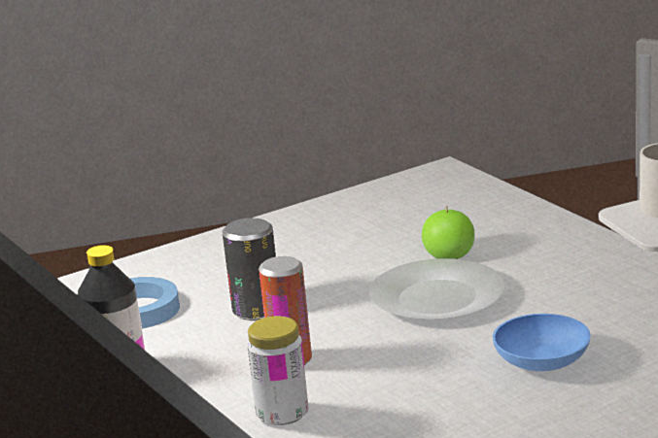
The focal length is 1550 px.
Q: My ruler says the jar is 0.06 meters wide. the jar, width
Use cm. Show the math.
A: True size ~ 6.0 cm (as stated)
Answer: 6.0 cm
